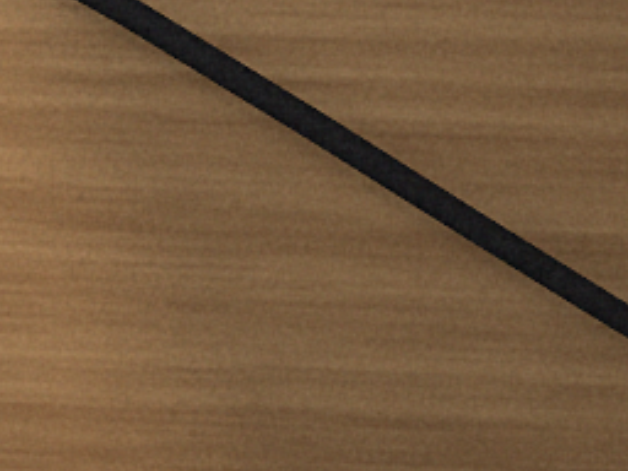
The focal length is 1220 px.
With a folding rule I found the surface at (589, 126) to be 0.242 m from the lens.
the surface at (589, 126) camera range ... 0.242 m
